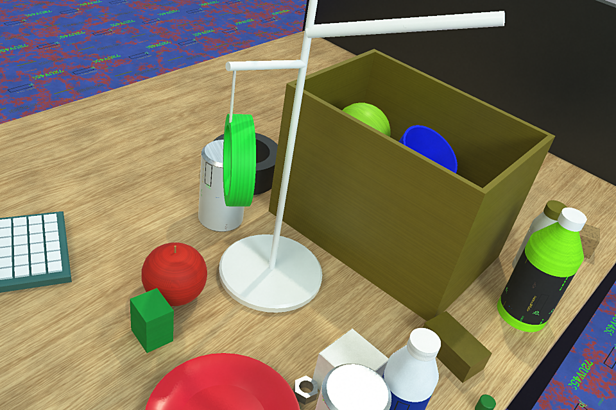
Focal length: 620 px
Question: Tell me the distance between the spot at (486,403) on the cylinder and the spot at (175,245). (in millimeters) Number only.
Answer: 405

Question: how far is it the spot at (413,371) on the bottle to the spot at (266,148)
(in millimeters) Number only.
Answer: 514

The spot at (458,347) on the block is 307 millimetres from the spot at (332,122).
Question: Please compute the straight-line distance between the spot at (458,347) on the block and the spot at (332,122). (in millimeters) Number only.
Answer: 307

